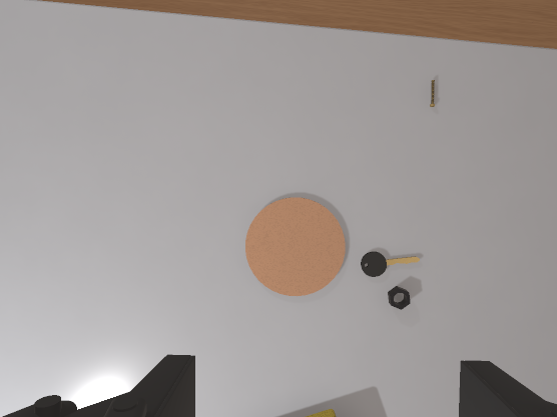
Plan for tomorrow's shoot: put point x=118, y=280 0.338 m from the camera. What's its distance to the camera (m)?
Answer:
0.407
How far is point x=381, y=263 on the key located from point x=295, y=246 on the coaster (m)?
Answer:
0.089
